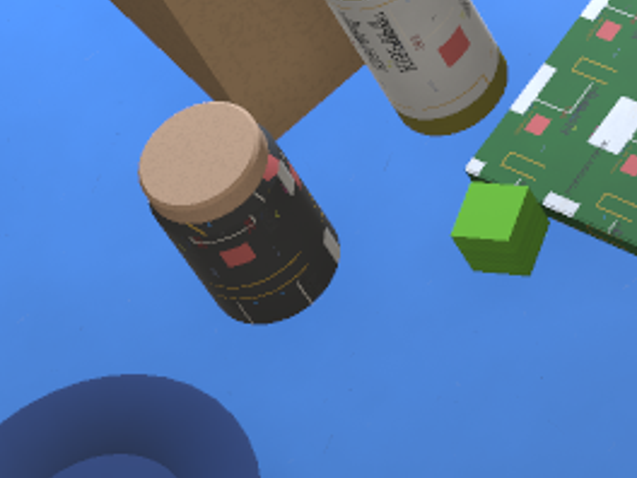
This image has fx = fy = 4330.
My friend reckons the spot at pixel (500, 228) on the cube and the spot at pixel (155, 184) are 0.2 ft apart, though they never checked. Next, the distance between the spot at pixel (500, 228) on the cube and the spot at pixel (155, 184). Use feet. 0.6 ft
